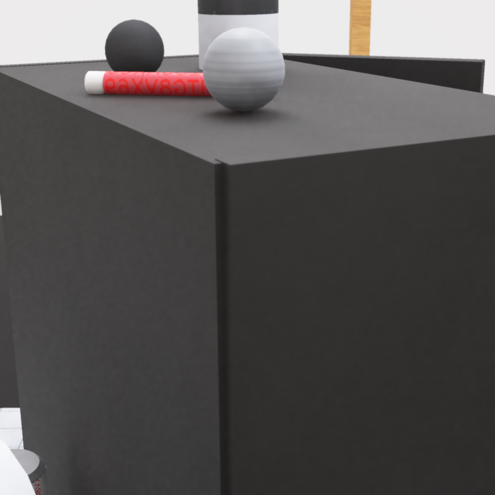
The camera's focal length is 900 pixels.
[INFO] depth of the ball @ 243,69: 44.6 centimeters
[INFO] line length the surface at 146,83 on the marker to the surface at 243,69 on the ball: 10 centimeters
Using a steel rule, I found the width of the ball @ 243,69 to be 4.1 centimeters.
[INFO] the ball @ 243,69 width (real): 4.1 centimeters
